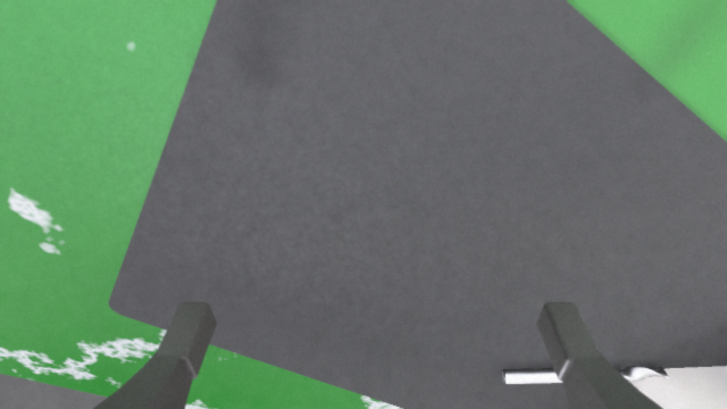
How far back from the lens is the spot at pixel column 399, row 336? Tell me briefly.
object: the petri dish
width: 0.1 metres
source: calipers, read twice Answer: The depth is 0.208 metres.
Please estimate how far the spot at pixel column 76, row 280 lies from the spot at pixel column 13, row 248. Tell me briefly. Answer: They're about 0.028 metres apart.
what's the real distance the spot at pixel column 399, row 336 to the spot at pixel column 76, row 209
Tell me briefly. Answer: Roughly 0.158 metres.
